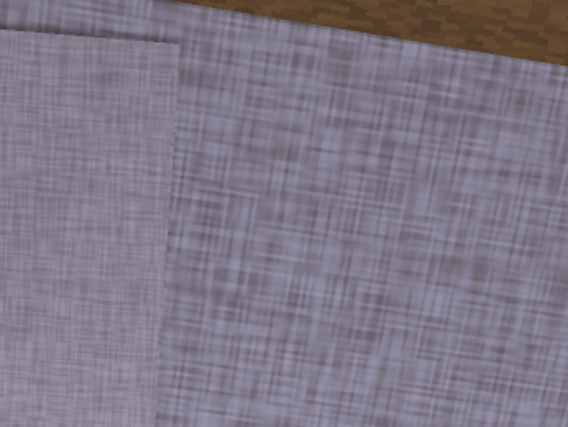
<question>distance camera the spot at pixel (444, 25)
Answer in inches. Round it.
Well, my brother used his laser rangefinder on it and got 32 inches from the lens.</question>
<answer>32 inches</answer>
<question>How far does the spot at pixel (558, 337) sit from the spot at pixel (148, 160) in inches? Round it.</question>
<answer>approximately 8 inches</answer>
